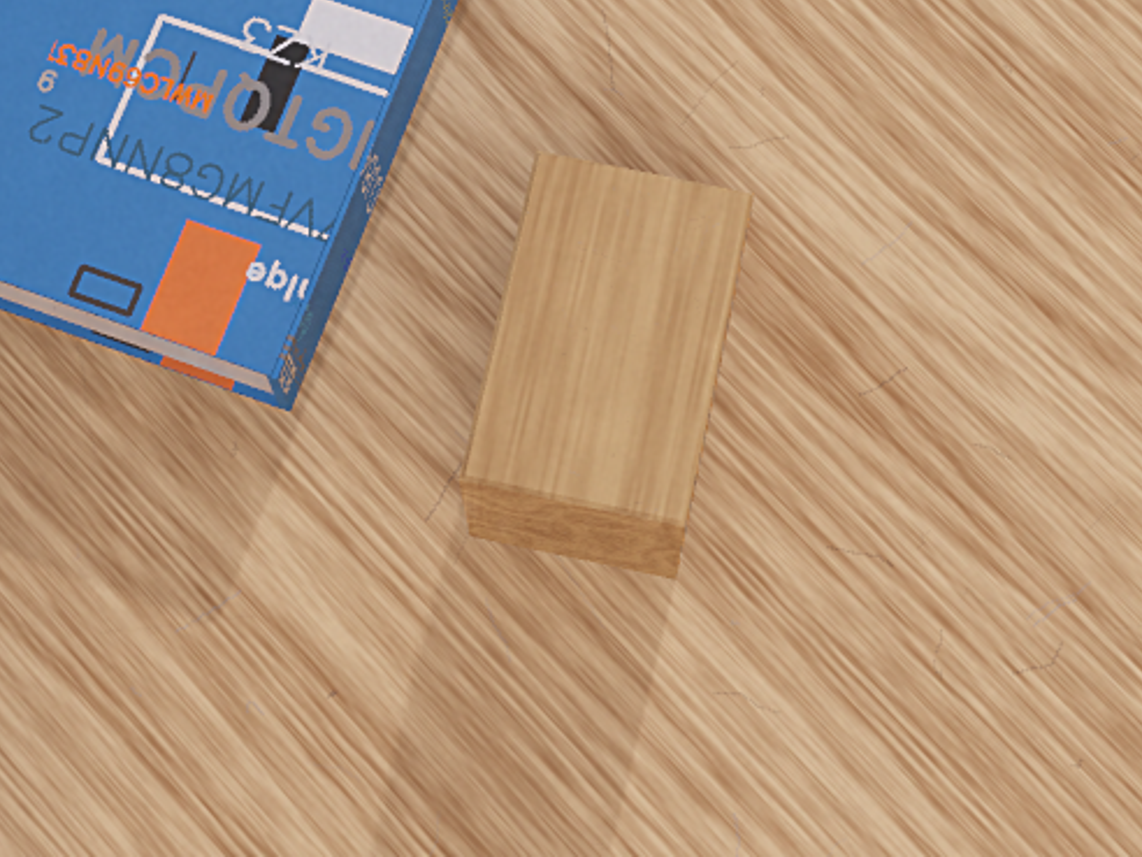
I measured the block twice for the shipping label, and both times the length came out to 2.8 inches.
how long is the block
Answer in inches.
2.8 inches
